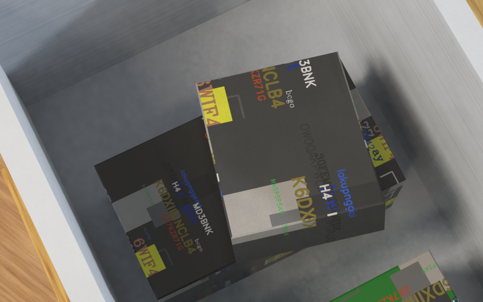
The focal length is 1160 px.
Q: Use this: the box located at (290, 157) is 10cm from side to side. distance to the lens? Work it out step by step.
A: Real size ≈ 10.0 cm (from the question)
Edge pixels: (216, 173), (365, 139)
Apparent size = sqrt((365 - 216)^2 + (173 - 139)^2) = 153 px
Depth = focal length * real size / apparent size = 1160 * 10.0 / 153 = 75.8 cm
